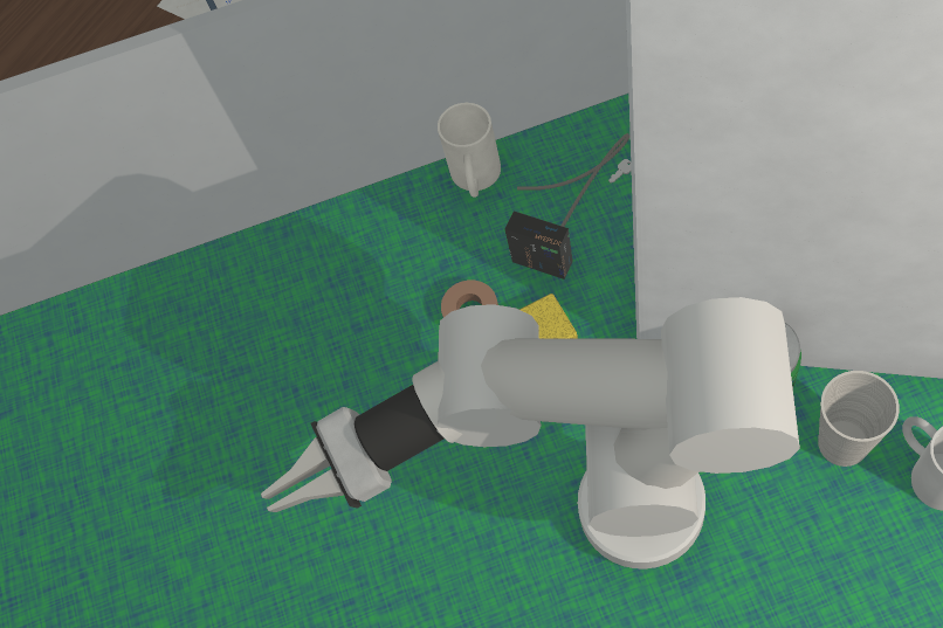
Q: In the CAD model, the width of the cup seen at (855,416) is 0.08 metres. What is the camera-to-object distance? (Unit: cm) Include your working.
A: True size ≈ 8.0 cm (from the question)
Edge pixels: (819, 448), (884, 380)
Size in the image = √((884 − 819)² + (448 − 380)²) = 94 px
Focal length ≈ 1100 px
Distance from the camera = focal length × true size ÷ size in the image = 1100 × 8.0 ÷ 94 = 93.6 cm
